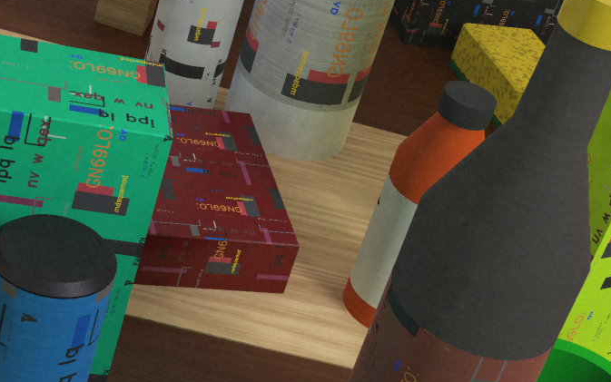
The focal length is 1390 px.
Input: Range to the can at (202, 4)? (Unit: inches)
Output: Approx. 34.8 inches.
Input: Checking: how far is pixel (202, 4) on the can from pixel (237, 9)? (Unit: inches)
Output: Approx. 1.1 inches.
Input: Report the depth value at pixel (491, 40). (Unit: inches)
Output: Approx. 43 inches.
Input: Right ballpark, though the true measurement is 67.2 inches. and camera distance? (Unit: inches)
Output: 67.2 inches.
